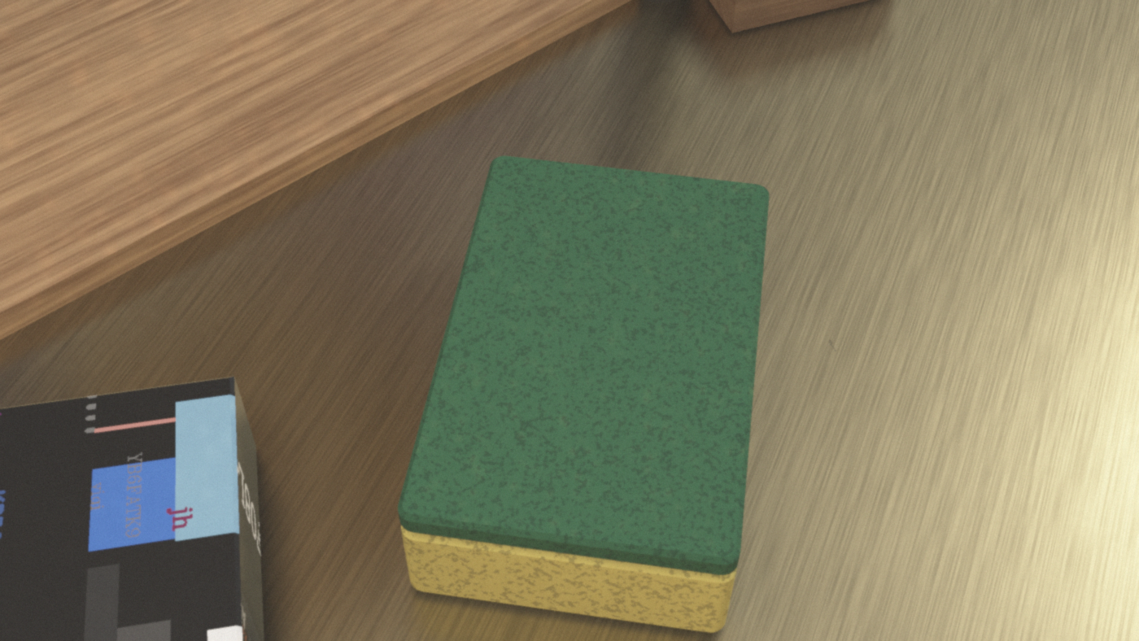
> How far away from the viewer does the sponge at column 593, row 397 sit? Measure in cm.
About 27 centimetres.
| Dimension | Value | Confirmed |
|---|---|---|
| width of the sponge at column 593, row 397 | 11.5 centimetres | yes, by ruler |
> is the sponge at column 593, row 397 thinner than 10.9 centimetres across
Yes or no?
No.
